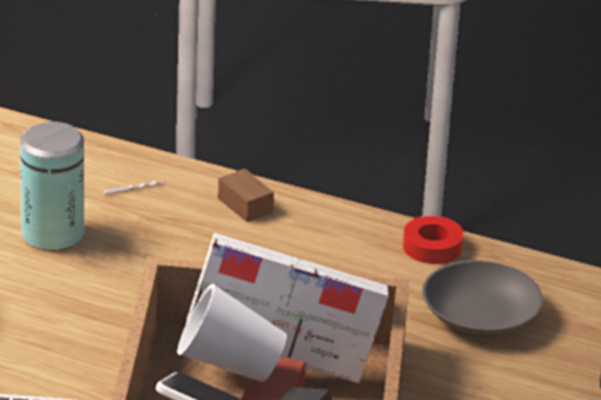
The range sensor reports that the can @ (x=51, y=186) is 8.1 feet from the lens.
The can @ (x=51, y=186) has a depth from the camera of 8.1 feet.
